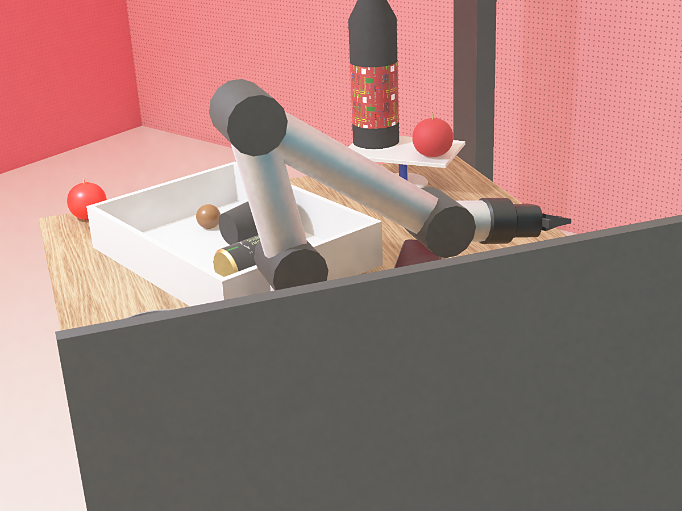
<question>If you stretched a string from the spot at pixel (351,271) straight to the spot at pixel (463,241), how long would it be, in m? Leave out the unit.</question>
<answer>0.2</answer>
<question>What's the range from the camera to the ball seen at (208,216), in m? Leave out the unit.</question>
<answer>1.8</answer>
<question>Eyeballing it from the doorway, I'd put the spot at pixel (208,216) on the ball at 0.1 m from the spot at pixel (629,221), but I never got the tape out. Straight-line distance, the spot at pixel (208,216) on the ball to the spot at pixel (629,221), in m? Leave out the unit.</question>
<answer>2.5</answer>
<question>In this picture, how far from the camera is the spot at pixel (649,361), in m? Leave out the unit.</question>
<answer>1.4</answer>
